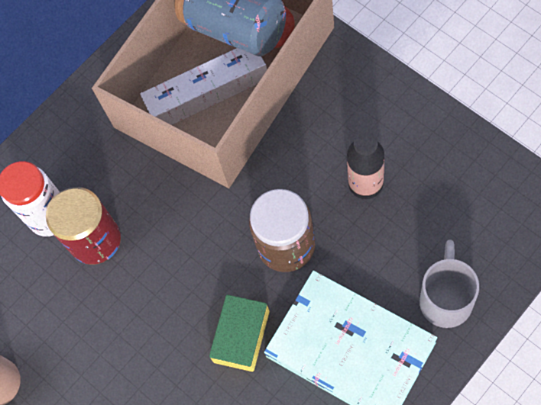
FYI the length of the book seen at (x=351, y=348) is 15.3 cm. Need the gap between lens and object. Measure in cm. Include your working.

True span = 15.3 cm (your figure)
Endpoints: (288, 312), (413, 382)
Apparent span = √((413 − 288)² + (382 − 312)²) = 143 px
Focal length ≈ 950 px
Depth = focal length × true span / apparent span = 950 × 15.3 / 143 = 101.6 cm
